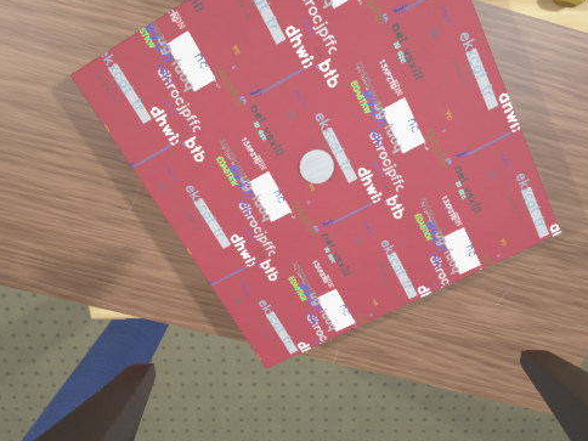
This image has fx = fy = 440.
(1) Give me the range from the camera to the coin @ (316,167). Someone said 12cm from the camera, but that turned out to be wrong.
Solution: 28.8cm
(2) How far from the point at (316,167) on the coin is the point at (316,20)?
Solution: 8.8cm
